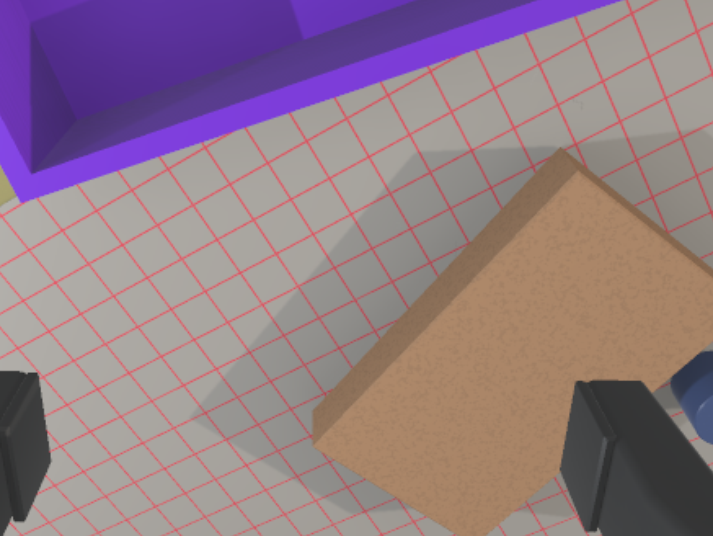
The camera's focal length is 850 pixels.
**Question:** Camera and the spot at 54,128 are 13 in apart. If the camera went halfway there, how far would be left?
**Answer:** It works out to 6.5 in.

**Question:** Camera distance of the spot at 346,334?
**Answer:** That's 16.3 in.

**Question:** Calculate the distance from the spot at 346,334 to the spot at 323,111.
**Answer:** 4.4 in

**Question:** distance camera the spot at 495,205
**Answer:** That's 15.2 in.

